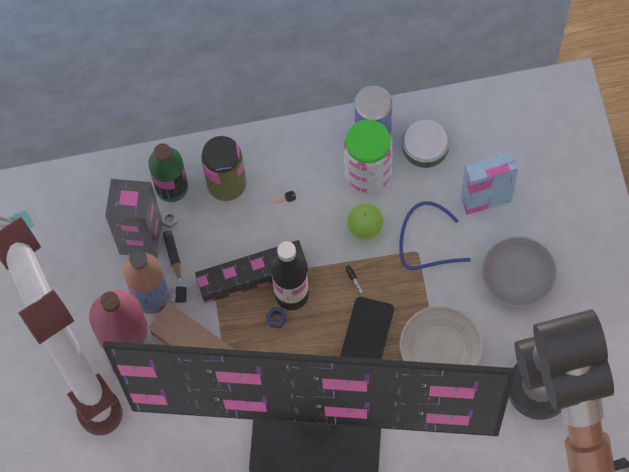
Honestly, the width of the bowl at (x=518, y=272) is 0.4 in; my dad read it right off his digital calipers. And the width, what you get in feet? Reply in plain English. That 0.4 in doesn't fit this picture. I'd estimate 0.4 feet.
